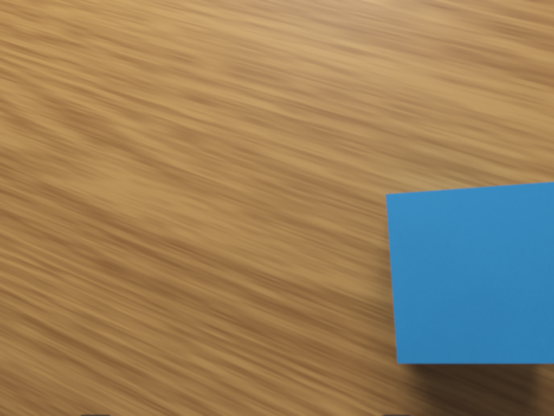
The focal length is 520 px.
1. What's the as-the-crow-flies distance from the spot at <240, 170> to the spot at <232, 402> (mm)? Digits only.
96
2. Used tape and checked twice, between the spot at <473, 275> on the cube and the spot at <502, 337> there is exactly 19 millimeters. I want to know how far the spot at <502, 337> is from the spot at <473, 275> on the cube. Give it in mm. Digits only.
19
